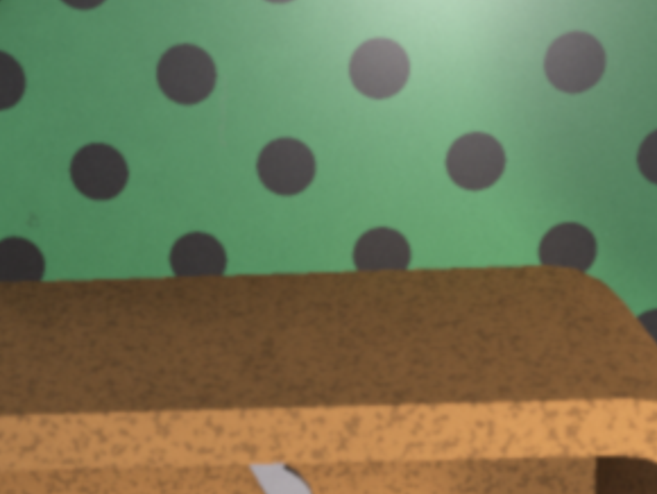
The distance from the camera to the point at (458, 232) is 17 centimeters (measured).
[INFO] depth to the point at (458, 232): 17 centimeters
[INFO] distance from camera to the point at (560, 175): 16.8 centimeters
